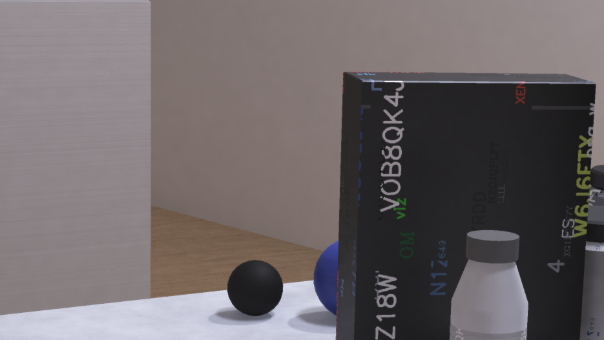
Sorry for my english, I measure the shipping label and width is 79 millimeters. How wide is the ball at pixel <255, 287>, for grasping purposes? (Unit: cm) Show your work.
Depth ~ 114.0 cm
Endpoints: (227, 287), (282, 287)
Apparent size = 282 - 227 = 55 px
Focal length ~ 1490 px
Real size = depth * apparent size / focal length = 114.0 * 55 / 1490 = 4.2 cm
